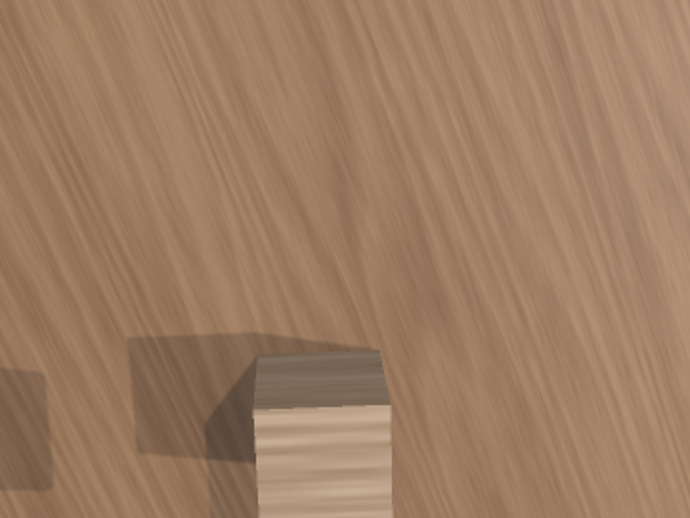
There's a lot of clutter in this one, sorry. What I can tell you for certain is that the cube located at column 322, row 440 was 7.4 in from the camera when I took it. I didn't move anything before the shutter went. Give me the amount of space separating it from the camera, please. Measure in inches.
That's given as 7.4 in.

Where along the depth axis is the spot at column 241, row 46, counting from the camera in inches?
That's 7.4 in.

